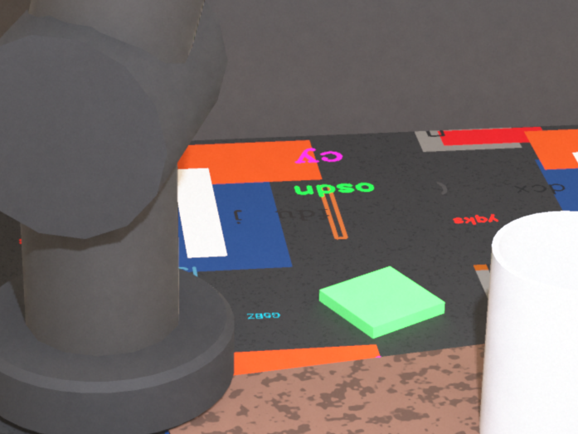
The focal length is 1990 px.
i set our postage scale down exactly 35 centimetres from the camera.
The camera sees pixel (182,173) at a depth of 126 centimetres.
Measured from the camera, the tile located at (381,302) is 110 centimetres away.
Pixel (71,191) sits 93 centimetres from the camera.
